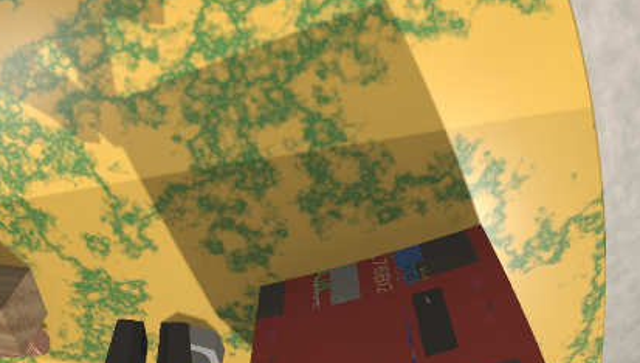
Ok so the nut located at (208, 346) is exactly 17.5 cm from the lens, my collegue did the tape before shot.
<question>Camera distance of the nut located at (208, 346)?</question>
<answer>17.5 cm</answer>
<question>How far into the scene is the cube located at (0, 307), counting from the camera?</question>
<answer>14.5 cm</answer>
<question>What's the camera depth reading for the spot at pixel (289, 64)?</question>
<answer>13.2 cm</answer>
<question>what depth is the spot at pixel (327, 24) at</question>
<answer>12.7 cm</answer>
